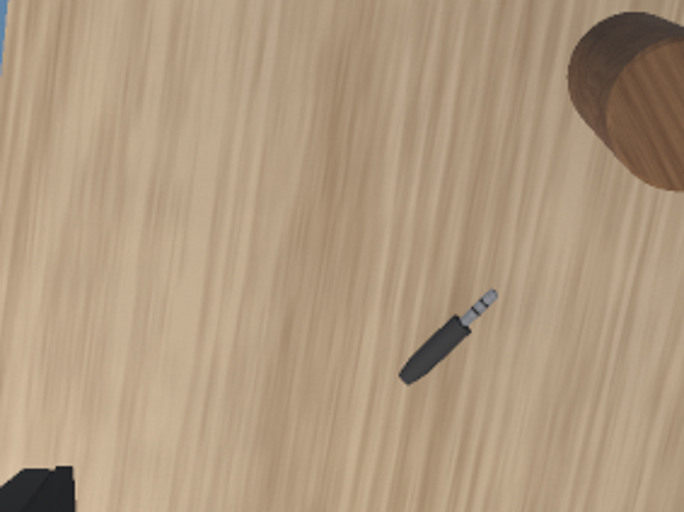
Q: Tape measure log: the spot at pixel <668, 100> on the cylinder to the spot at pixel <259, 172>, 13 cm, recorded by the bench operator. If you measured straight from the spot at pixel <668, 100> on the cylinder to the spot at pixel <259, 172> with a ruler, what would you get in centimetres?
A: 13 cm
